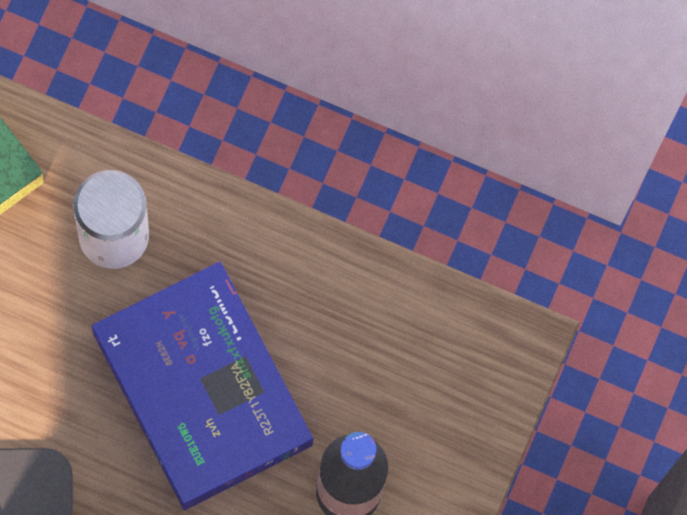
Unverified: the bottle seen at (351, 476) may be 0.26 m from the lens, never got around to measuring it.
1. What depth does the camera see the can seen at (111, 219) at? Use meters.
3
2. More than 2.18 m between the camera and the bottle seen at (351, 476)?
yes
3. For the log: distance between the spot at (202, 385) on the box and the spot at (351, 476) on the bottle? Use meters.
0.22
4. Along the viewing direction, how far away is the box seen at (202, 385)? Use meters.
3.05
